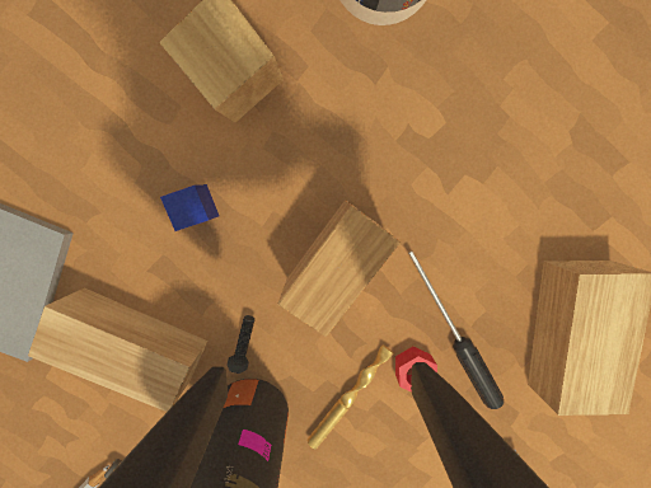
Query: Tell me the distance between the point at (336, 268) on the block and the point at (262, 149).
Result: They're about 3.6 inches apart.
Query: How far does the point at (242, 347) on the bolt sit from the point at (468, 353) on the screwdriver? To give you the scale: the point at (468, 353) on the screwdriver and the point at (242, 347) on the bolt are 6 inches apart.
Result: It comes to 6 inches.
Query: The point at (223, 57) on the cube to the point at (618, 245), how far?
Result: It comes to 10.6 inches.
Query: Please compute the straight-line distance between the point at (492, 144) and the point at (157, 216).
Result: I get 8.6 inches.
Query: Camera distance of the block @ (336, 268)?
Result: 6.6 inches from the camera.
